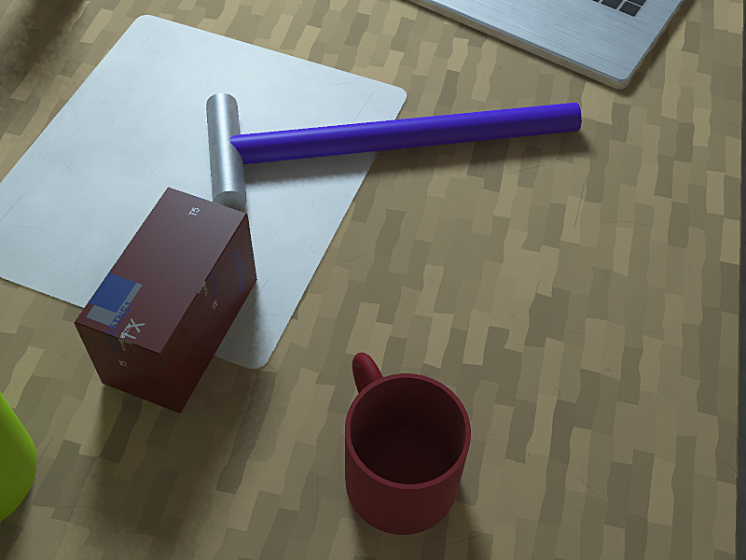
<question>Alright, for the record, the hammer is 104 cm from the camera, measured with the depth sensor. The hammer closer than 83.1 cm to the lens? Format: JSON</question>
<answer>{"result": false}</answer>
